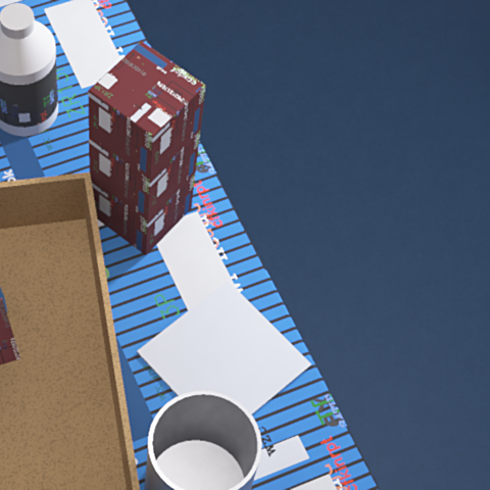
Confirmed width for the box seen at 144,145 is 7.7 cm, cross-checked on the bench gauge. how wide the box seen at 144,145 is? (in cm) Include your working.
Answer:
Physical span = 7.7 cm, as given
No estimate is needed, so the answer is 7.7 cm.
